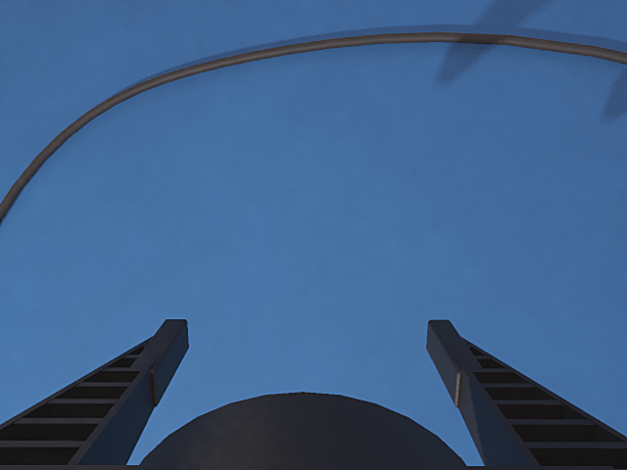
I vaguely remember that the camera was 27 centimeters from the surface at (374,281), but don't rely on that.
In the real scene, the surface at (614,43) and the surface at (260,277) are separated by 21.4 centimeters, point to point.
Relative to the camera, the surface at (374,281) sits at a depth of 22.1 centimeters.
